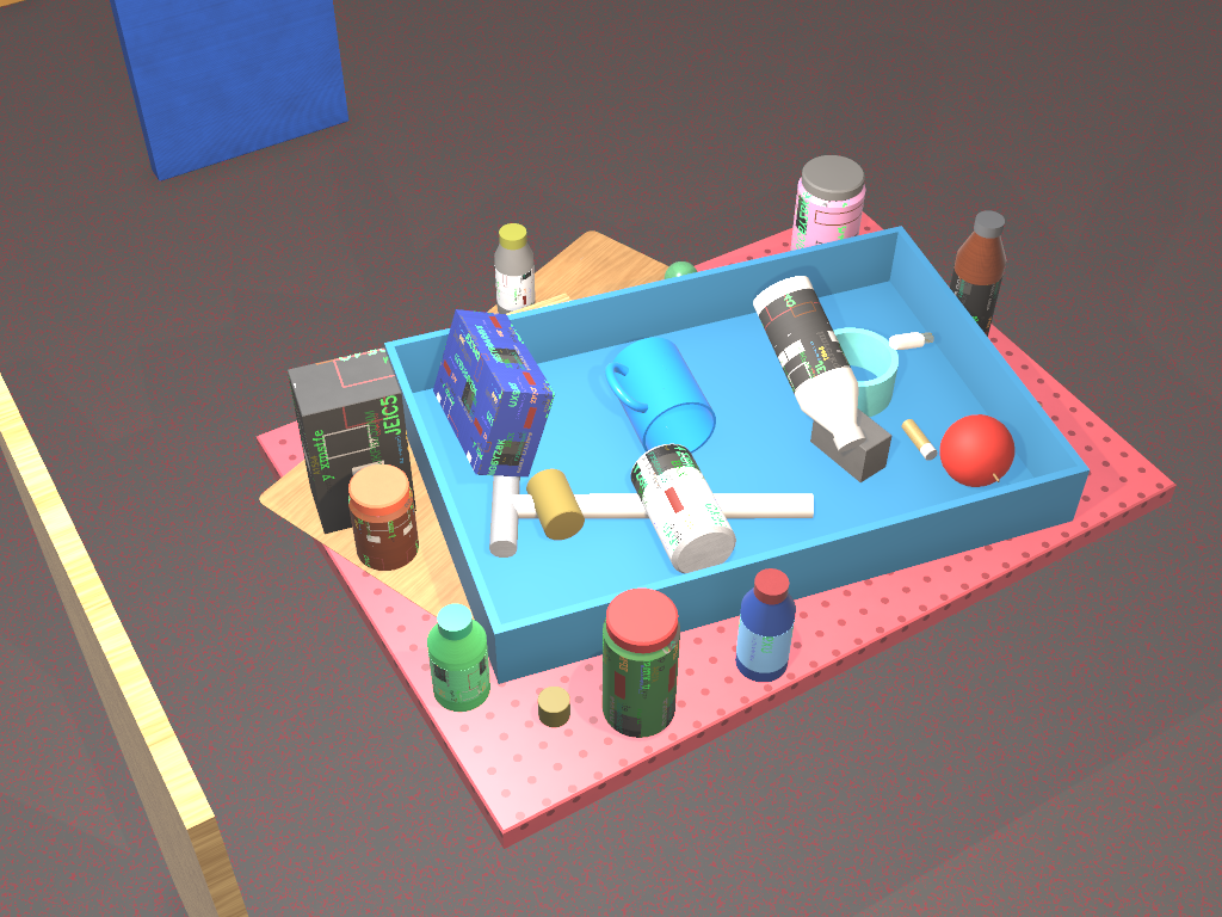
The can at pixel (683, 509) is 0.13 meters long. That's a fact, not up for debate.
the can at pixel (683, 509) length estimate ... 0.13 meters
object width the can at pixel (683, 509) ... 0.06 meters
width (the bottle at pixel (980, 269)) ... 0.05 meters
